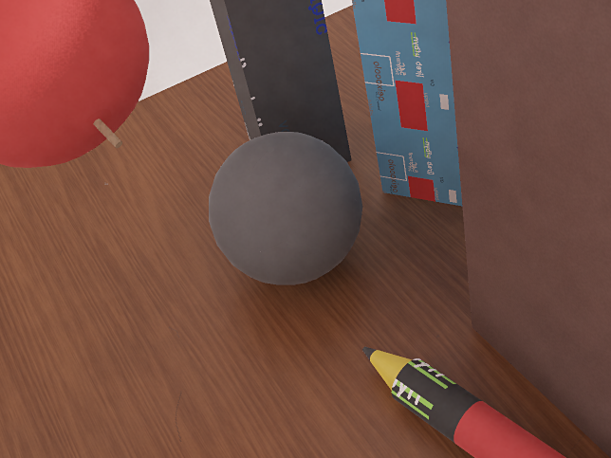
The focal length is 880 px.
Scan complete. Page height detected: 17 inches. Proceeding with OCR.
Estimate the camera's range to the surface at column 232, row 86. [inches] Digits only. 20.4
